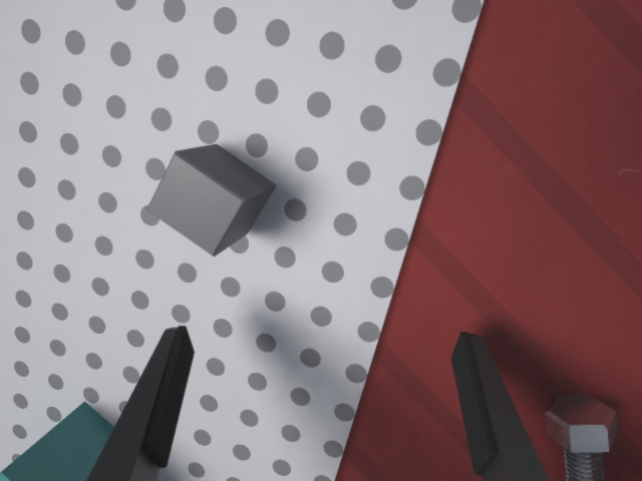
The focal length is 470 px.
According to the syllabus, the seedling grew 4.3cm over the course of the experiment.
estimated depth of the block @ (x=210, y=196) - 11.7cm.
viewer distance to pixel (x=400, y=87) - 12.3cm.
